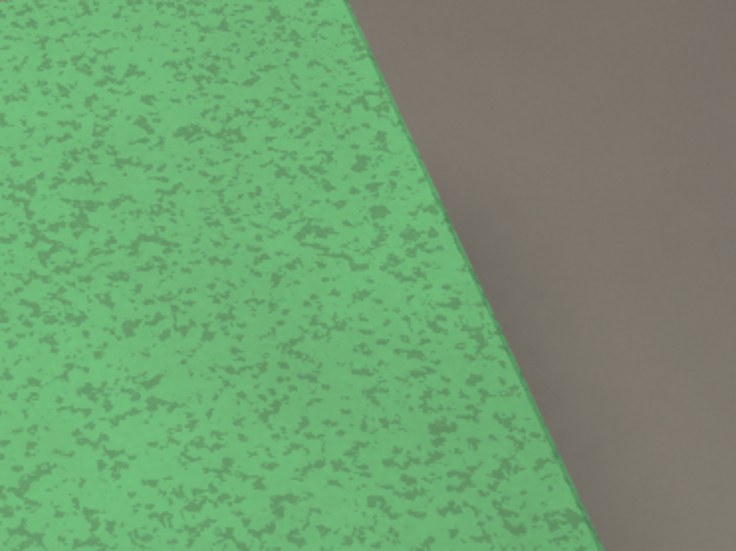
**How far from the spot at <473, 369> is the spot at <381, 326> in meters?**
approximately 0.01 metres

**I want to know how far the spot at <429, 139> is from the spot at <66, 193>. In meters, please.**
approximately 0.074 metres

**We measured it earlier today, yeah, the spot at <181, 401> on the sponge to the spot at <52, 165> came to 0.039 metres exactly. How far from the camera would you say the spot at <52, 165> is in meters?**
approximately 0.279 metres

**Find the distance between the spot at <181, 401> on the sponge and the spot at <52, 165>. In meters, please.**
0.039 metres

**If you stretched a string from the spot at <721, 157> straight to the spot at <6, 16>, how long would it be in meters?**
approximately 0.101 metres

